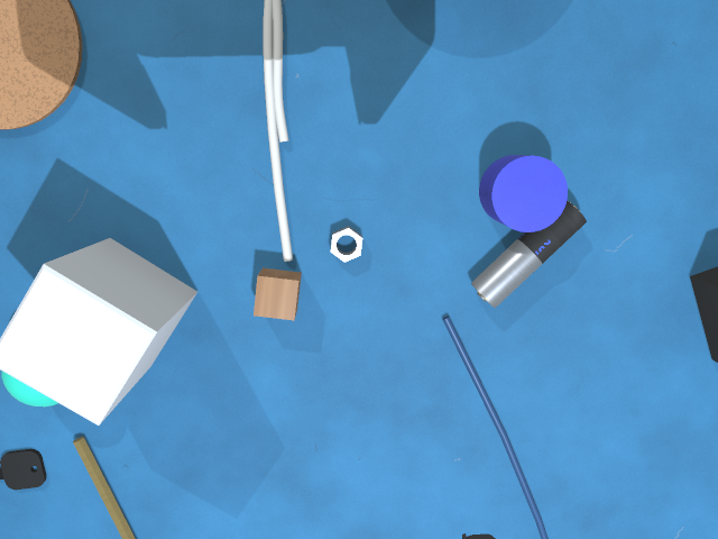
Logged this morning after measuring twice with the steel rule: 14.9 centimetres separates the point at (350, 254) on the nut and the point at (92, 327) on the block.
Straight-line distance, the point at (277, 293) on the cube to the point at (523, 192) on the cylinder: 15.1 centimetres.
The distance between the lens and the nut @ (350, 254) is 37.6 centimetres.
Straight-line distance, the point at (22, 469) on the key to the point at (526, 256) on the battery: 34.6 centimetres.
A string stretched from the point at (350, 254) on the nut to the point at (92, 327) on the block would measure 14.9 centimetres.
